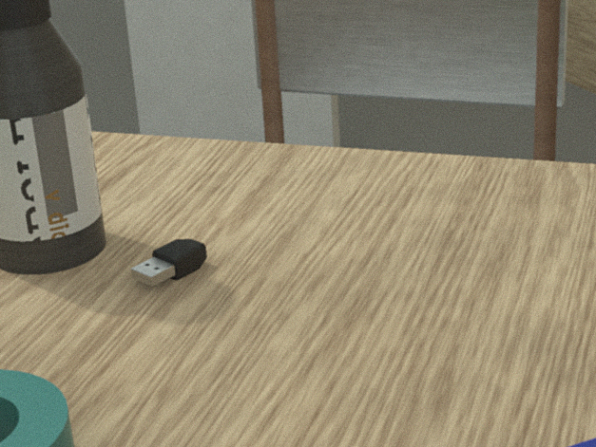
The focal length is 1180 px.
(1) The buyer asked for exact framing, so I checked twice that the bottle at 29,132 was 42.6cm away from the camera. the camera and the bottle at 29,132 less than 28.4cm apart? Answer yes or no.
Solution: No.
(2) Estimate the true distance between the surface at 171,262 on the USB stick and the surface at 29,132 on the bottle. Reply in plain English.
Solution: It comes to 7cm.
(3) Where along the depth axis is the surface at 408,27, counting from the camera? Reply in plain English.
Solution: The depth is 148cm.
